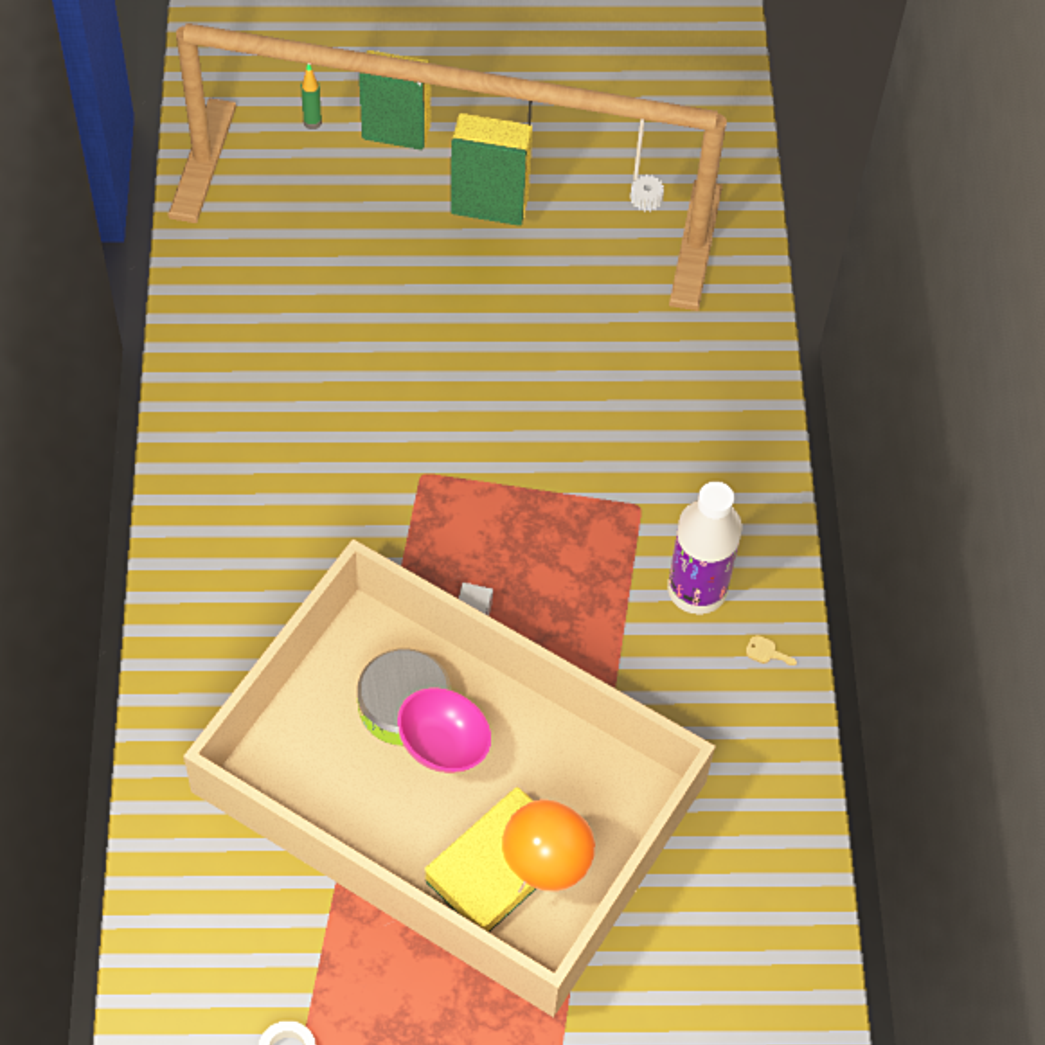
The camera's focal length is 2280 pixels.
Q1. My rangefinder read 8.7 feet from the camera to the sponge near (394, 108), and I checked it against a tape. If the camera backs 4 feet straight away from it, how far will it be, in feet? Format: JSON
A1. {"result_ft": 12.7}

